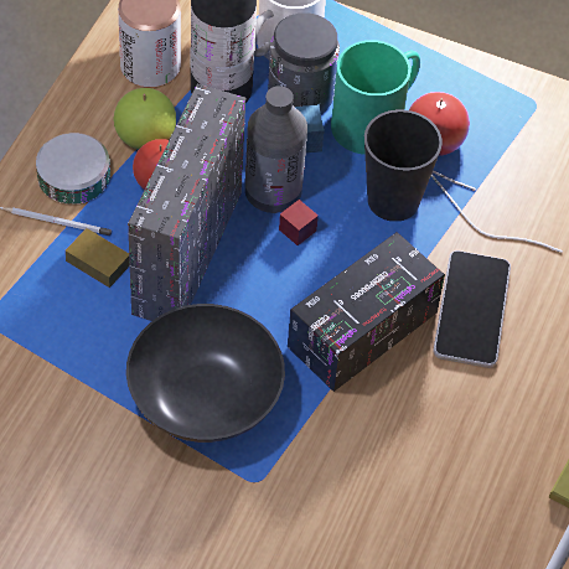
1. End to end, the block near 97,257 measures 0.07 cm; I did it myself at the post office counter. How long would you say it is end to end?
That 0.07 cm doesn't fit this picture. I'd estimate 0.07 metres.
